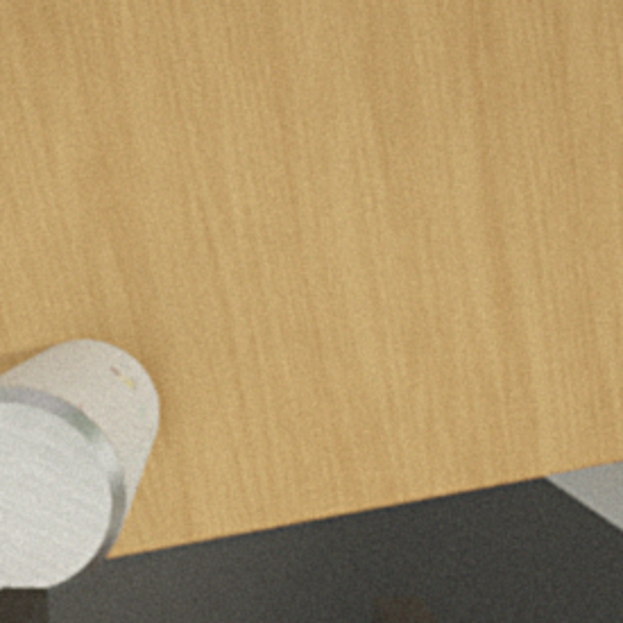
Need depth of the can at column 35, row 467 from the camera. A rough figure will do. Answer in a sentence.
The camera sees the can at column 35, row 467 at a depth of 19 cm.
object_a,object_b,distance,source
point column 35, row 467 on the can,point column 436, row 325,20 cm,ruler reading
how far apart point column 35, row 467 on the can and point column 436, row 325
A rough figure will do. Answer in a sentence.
Measured in 3D, the distance from point column 35, row 467 on the can to point column 436, row 325 is 20 cm.
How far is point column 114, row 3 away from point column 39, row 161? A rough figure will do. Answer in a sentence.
A string stretched from point column 114, row 3 to point column 39, row 161 would measure 7 cm.
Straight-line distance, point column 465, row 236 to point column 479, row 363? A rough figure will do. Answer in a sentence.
From point column 465, row 236 to point column 479, row 363 it is 6 cm.
